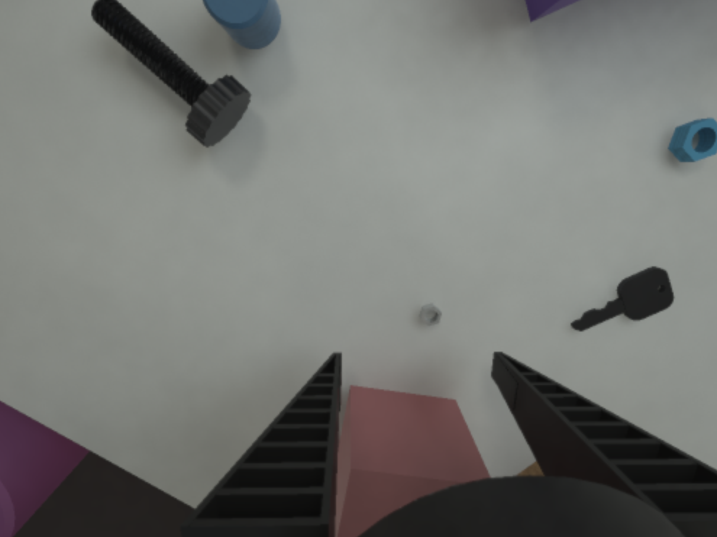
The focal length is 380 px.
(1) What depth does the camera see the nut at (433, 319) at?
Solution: 19.5cm
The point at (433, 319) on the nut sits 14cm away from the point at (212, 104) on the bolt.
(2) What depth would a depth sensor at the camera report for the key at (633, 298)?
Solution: 19.8cm
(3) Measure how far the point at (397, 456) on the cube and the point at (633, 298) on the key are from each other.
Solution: 14.6cm
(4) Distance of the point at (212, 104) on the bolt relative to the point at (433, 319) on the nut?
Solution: 14cm
